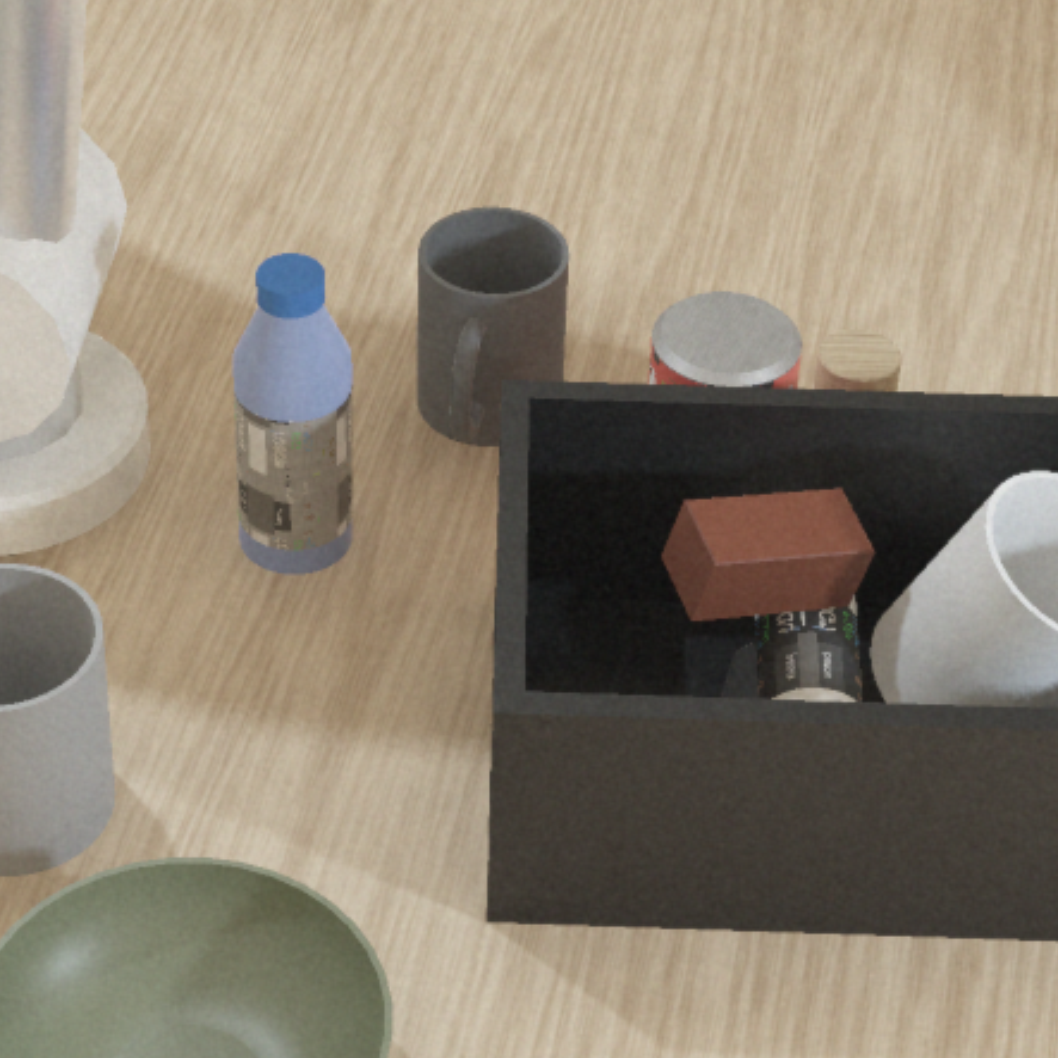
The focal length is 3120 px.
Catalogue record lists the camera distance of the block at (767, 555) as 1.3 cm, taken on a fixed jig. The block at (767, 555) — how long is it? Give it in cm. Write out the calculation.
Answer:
1.3 cm can't be right, so I'll go by the picture.
Depth ≈ 129.4 cm
Edge pixels: (665, 562), (870, 546)
Span in pixels = √((870 − 665)² + (562 − 546)²) = 206 px
Physical span = depth × span in pixels ÷ focal length = 129.4 × 206 ÷ 3120 = 8.5 cm
